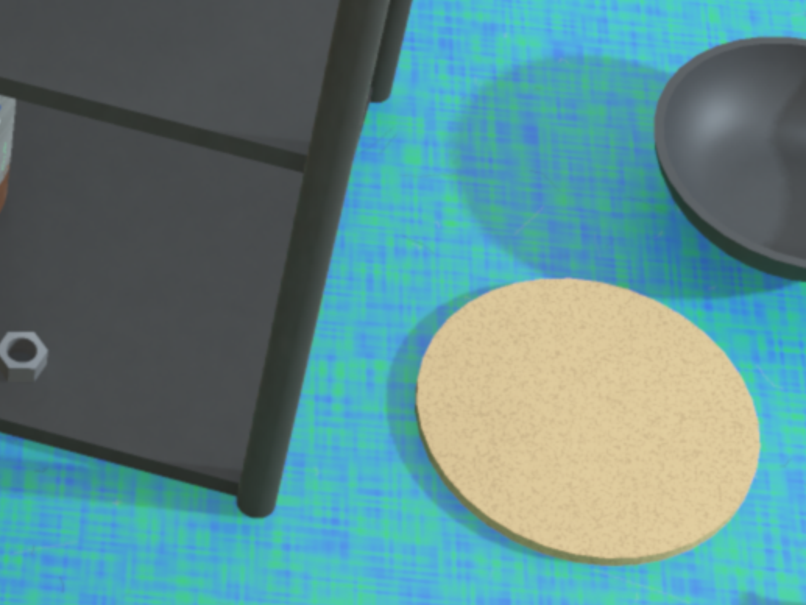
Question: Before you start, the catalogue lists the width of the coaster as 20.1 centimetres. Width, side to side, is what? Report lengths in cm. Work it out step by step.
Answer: True size ≈ 20.1 cm (given)
No estimate is needed, so the answer is 20.1 cm.
